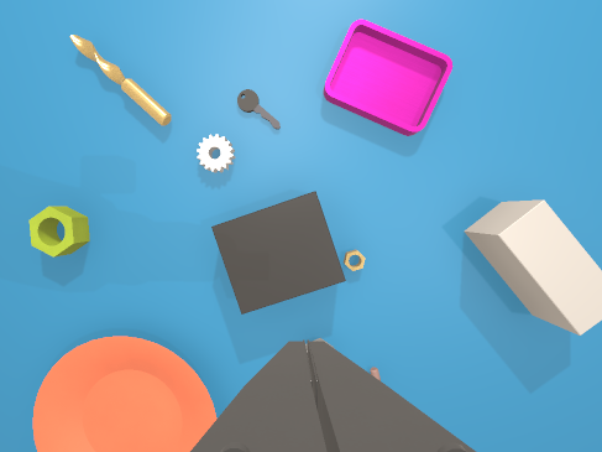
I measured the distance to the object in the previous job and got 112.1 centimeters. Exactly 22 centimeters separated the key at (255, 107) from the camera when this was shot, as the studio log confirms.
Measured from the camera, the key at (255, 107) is 22 centimeters away.
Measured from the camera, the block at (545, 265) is 19.5 centimeters away.
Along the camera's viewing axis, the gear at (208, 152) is 21.5 centimeters out.
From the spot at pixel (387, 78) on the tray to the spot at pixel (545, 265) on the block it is 16.2 centimeters.
